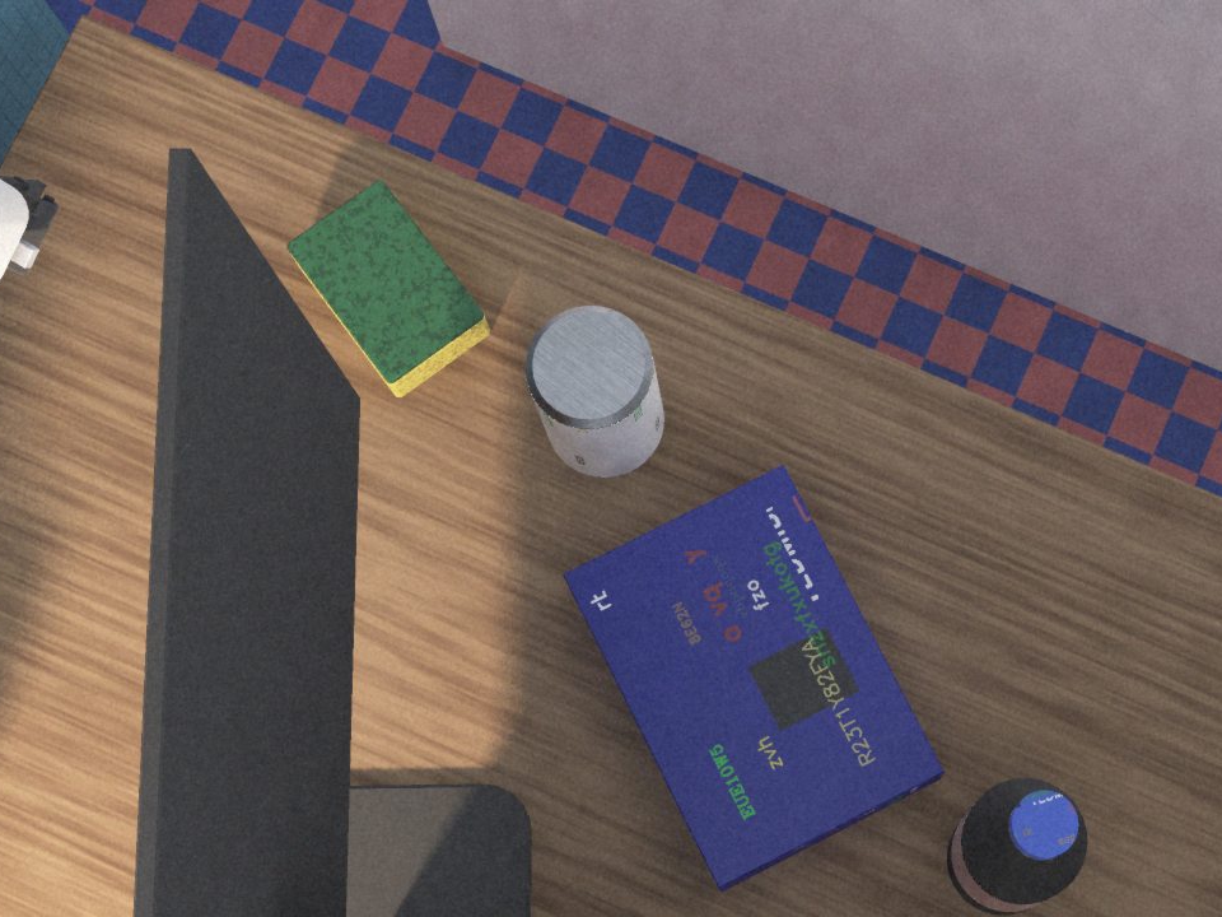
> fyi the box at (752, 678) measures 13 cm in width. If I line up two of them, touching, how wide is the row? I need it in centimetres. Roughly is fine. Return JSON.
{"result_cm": 26}
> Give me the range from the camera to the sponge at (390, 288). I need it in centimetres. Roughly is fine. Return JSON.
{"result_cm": 134}
